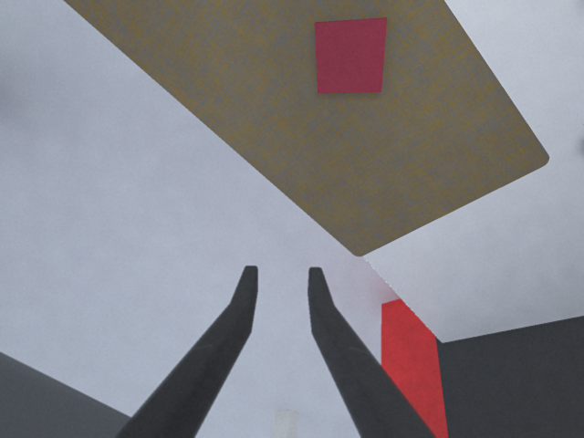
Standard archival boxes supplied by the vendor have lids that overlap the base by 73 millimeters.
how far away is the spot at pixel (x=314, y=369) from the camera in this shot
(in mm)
2249 millimeters.
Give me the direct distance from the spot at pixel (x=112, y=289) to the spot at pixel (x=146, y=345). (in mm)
691 millimeters.
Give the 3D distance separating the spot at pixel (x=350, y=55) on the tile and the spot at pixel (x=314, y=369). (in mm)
2238 millimeters.
